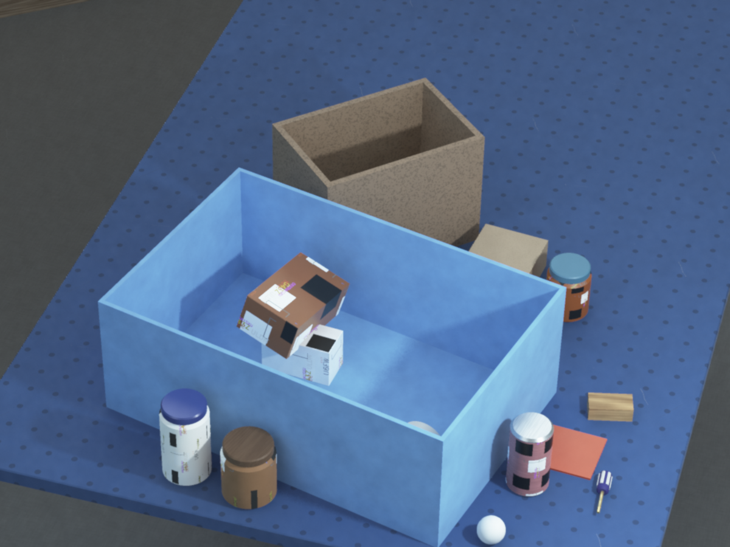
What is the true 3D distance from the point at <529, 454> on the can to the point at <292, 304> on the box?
0.47 meters
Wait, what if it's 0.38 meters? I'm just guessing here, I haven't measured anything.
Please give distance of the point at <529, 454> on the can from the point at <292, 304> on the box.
0.47 meters
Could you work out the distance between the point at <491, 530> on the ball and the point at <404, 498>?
0.14 meters
